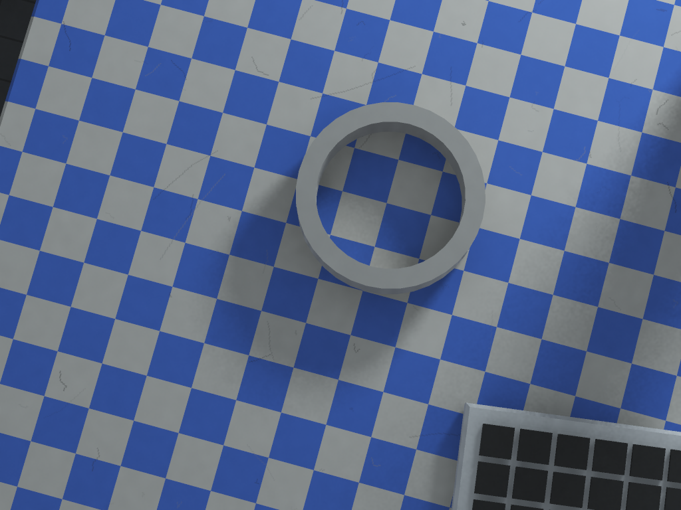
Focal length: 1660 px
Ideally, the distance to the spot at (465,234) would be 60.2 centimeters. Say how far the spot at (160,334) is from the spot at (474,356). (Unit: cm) Straight line: 16.2 centimeters.
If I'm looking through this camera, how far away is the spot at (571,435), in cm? Roughly 83.1 centimeters from the viewpoint.
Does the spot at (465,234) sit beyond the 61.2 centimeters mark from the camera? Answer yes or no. Yes.
